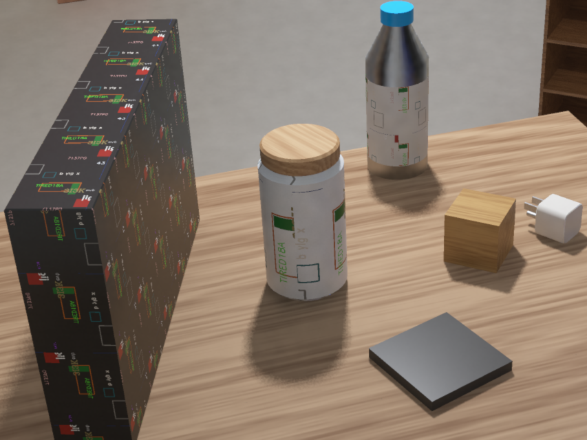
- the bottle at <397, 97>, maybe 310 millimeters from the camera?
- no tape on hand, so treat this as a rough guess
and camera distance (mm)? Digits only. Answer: 1034
